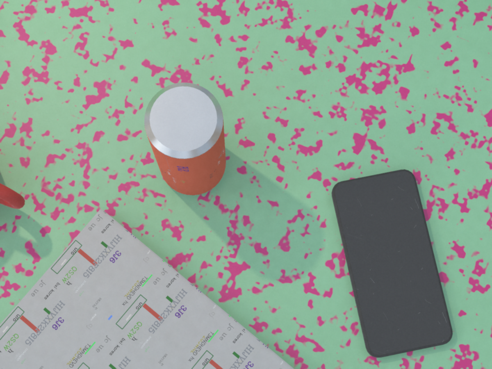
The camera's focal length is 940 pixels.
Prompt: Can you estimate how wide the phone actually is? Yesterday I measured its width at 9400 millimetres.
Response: Roughly 68 millimetres. The 9400 millimetres figure must have the wrong number or unit.

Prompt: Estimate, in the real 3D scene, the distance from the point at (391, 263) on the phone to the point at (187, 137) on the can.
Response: 210 millimetres

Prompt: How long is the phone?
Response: 141 millimetres

